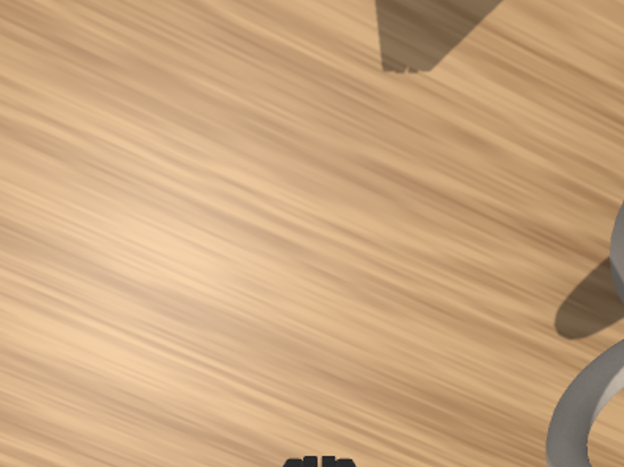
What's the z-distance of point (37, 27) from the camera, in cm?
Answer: about 22.6 cm
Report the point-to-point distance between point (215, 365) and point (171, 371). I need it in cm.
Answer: about 1.3 cm
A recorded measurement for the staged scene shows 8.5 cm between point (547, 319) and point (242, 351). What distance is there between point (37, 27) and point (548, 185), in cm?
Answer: about 13.5 cm
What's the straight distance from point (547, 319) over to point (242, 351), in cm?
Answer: 8.5 cm
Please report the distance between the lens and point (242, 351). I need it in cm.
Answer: about 26.3 cm
